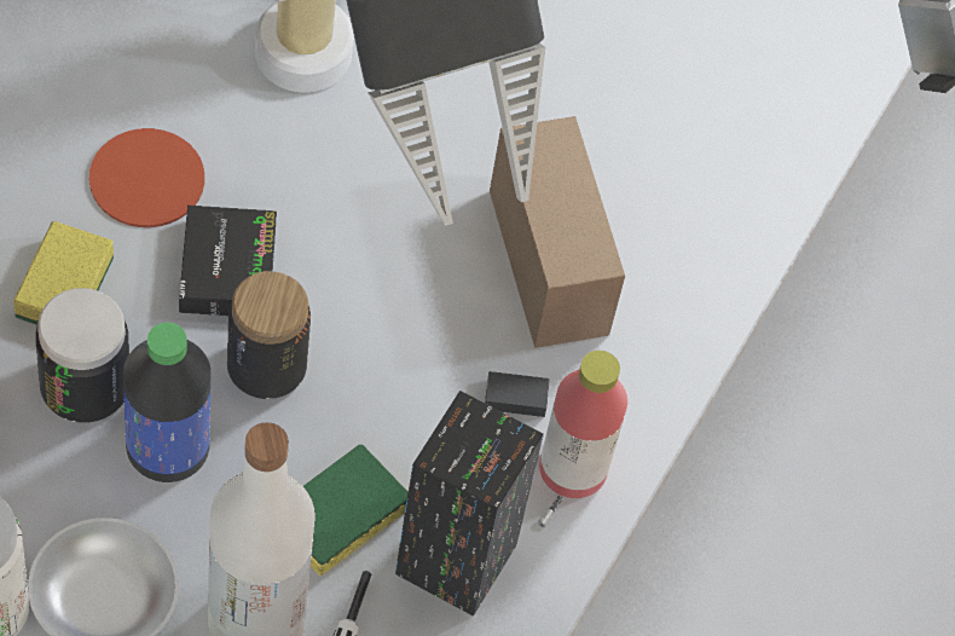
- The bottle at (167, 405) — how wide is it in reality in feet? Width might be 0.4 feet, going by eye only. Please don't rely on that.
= 0.2
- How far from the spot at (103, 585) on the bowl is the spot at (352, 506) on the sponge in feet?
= 0.7
